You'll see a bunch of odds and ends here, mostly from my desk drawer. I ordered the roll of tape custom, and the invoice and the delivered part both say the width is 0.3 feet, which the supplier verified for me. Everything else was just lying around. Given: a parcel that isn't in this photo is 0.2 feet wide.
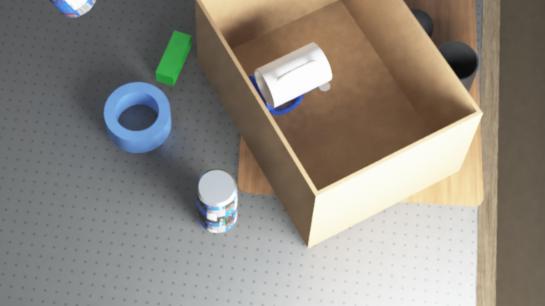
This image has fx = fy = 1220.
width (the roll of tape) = 0.3 feet.
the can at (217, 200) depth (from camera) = 5.2 feet.
